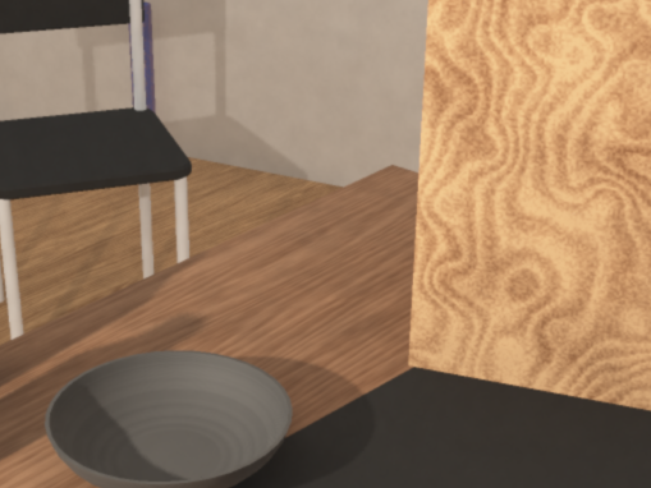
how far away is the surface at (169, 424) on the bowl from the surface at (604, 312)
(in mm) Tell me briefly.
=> It comes to 358 millimetres.
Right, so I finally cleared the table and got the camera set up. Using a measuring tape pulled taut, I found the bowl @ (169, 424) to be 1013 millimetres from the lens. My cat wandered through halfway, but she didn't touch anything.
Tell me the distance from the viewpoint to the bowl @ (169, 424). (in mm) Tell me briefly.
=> That's given as 1013 millimetres.
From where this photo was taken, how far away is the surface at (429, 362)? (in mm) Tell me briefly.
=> The camera is 1104 millimetres from the surface at (429, 362).
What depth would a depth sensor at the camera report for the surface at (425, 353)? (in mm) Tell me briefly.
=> That's 1101 millimetres.
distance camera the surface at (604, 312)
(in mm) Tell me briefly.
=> Depth: 1032 millimetres.
